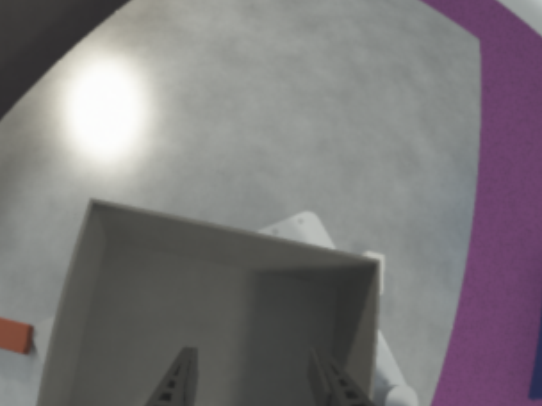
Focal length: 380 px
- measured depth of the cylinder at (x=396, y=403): 301 mm
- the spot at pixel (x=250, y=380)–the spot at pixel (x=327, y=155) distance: 265 mm
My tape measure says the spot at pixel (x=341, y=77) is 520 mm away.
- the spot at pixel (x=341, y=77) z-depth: 520 mm
